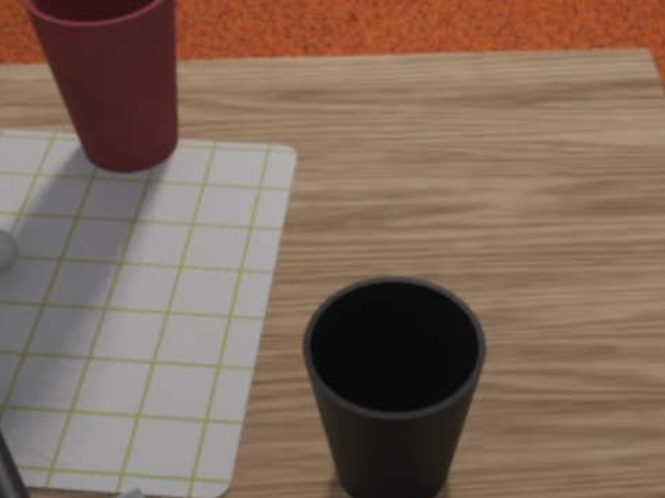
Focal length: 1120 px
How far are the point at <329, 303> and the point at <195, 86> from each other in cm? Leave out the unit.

30.2

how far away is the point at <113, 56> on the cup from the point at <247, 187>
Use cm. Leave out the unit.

11.3

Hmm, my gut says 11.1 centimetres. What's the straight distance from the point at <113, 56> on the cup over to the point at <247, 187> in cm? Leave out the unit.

11.3

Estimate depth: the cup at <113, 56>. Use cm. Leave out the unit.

61.1

